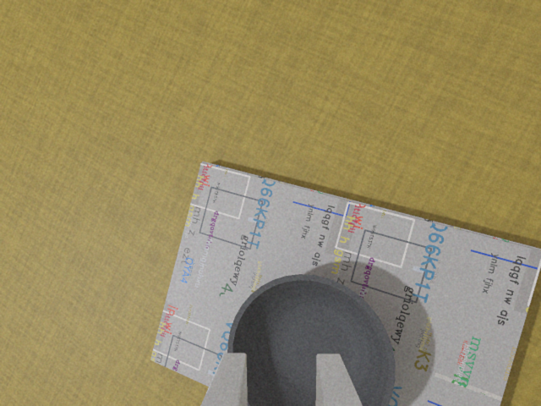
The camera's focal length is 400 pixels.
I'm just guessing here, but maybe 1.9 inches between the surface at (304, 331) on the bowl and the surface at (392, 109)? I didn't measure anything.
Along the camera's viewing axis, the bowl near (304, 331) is 8.7 inches out.
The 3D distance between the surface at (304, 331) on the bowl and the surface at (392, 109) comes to 5.2 inches.
